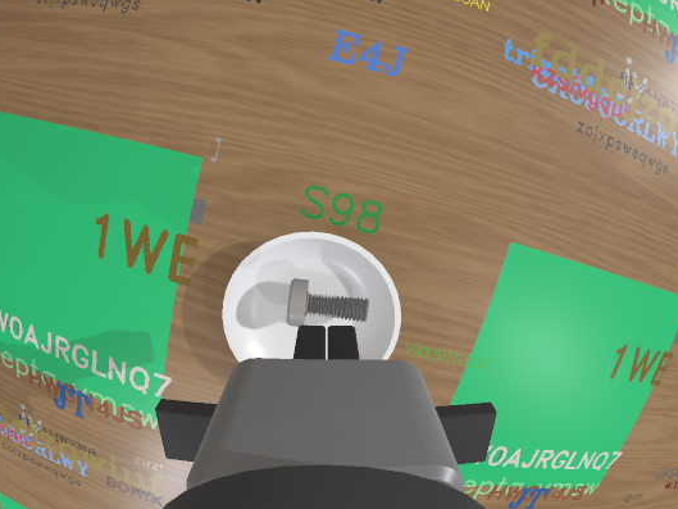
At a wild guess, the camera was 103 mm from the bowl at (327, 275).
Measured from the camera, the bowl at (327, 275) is 211 mm away.
